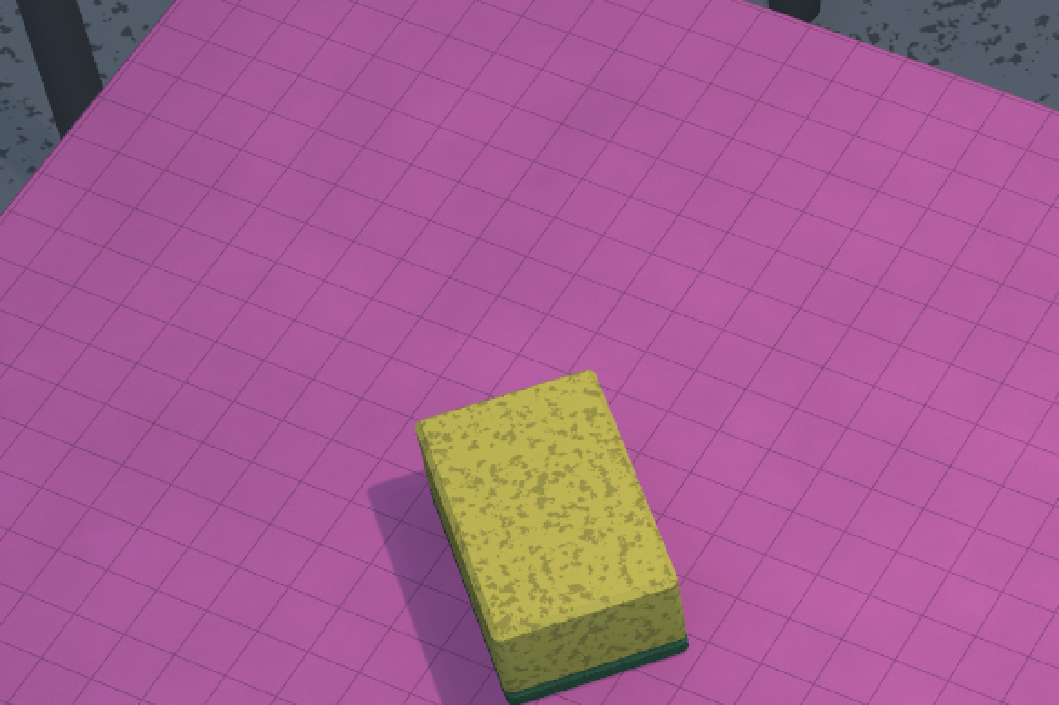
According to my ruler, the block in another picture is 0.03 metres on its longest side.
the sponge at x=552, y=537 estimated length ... 0.09 metres.
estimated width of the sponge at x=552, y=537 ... 0.06 metres.
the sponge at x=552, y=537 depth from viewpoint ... 1.3 metres.
